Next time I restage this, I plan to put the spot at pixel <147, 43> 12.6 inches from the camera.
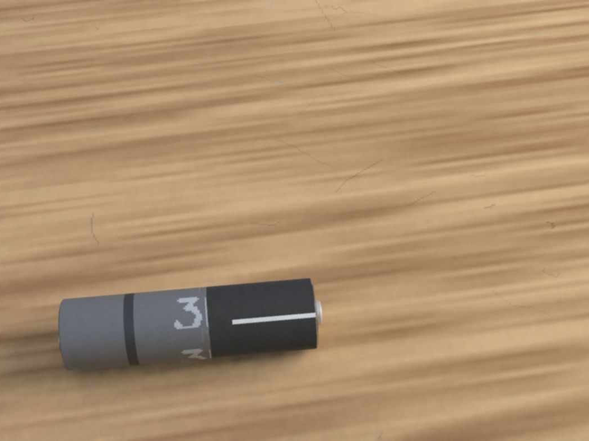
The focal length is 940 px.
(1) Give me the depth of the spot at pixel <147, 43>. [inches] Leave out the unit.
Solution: 10
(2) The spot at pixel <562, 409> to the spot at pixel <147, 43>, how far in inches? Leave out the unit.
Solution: 5.7
